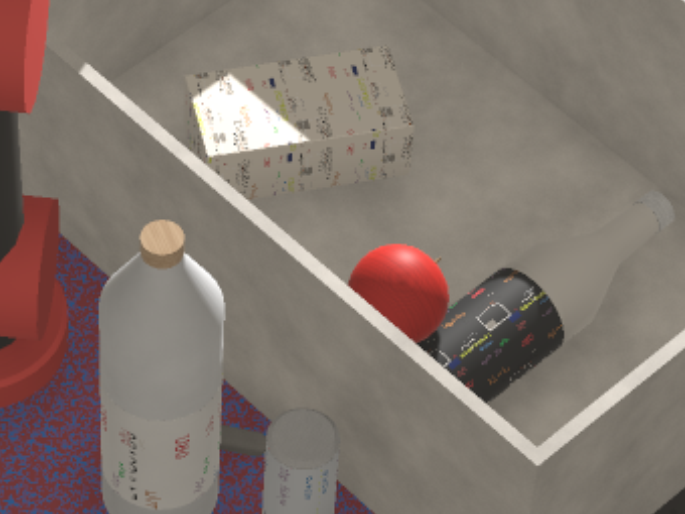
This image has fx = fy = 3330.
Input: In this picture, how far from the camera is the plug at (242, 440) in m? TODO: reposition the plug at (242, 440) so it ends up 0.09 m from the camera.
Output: 2.52 m.
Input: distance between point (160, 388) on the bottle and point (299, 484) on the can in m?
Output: 0.13 m.
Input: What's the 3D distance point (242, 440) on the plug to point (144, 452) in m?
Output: 0.15 m.
